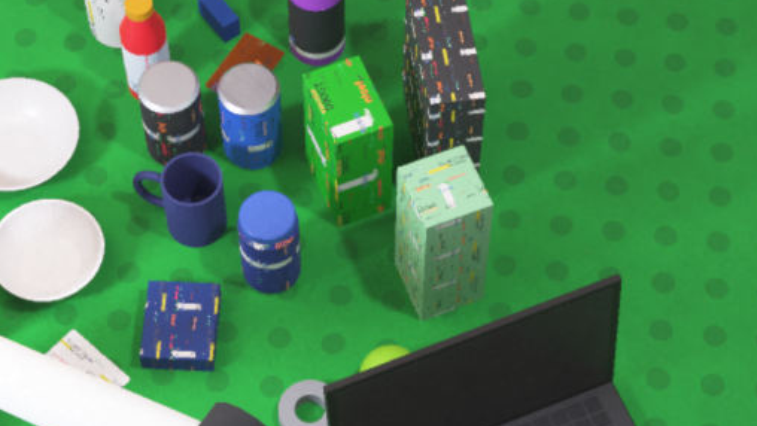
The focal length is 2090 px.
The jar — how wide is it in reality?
approx. 0.06 metres
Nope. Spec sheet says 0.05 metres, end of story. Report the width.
0.05 metres
